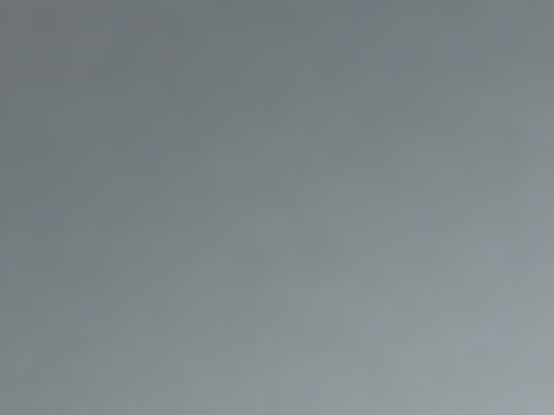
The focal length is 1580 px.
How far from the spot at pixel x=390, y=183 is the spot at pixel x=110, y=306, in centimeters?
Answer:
Around 3.2 cm.
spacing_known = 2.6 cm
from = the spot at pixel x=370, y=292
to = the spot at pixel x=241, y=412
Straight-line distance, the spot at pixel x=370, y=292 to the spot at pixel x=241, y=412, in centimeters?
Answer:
2.6 cm.
